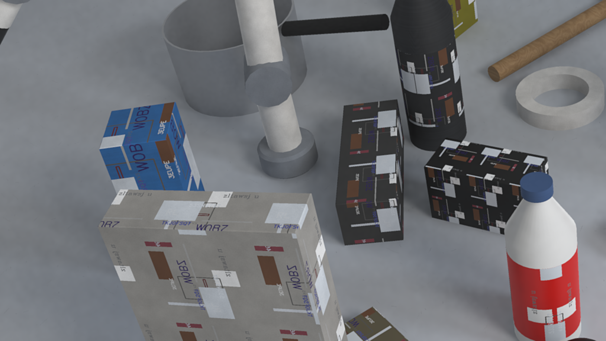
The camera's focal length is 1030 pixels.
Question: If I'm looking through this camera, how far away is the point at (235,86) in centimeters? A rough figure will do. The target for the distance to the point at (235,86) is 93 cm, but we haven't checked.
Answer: Depth: 148 cm.

